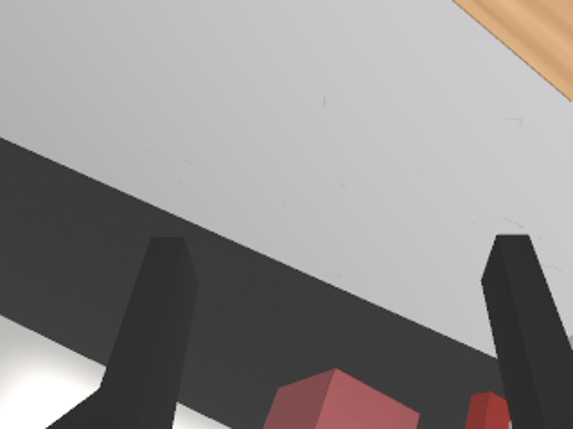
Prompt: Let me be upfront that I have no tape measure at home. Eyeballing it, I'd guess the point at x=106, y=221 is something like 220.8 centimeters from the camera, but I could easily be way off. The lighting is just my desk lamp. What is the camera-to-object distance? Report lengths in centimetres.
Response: 226.9 centimeters

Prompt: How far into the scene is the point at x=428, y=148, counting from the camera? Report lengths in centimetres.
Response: 27.6 centimeters

